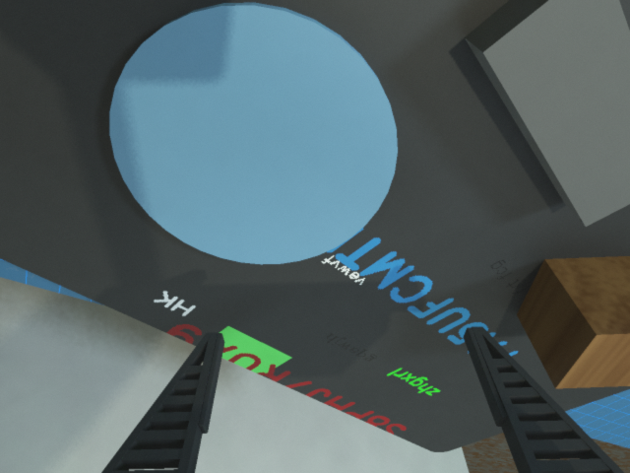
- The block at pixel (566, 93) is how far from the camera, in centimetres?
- 10.6cm
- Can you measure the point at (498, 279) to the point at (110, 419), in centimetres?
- 46.6cm
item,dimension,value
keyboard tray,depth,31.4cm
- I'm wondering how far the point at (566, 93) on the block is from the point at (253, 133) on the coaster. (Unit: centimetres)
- 9.2cm
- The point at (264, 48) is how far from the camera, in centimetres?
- 10.8cm
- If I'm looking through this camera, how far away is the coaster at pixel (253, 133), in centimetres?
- 12.4cm
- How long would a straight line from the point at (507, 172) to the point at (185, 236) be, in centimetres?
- 12.6cm
